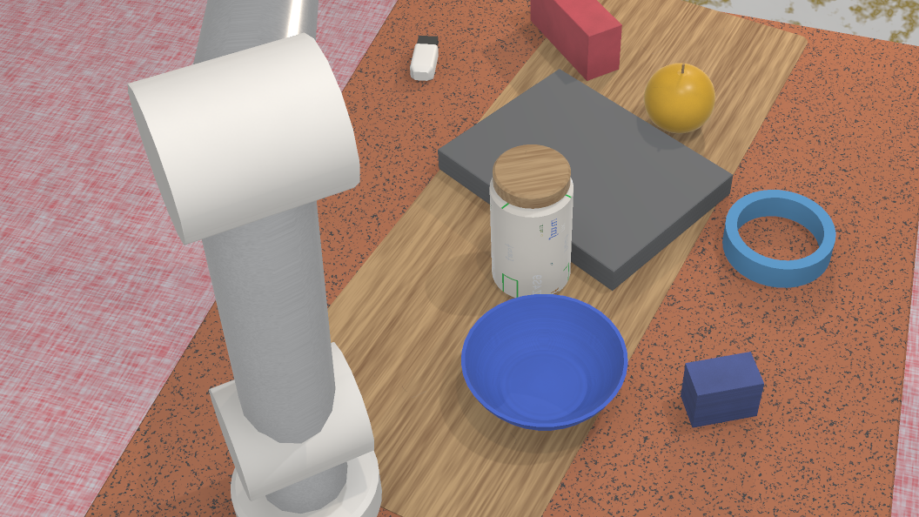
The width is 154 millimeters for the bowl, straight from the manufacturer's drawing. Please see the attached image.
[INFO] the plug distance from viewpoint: 1507 millimeters.
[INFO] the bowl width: 154 millimeters.
